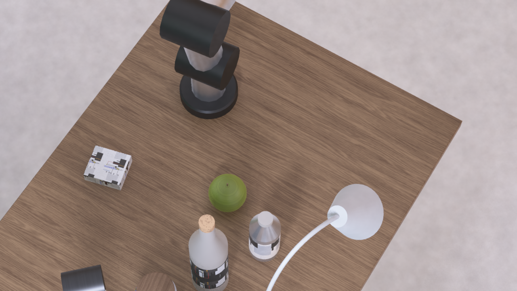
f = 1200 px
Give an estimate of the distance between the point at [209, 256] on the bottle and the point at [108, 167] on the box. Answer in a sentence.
My estimate is 0.39 m.
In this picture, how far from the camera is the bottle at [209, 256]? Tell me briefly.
2.28 m.
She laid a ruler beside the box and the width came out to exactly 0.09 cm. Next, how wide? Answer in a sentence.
Roughly 0.09 m. The 0.09 cm figure must have the wrong number or unit.
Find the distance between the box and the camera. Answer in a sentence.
I'd estimate 2.55 m.
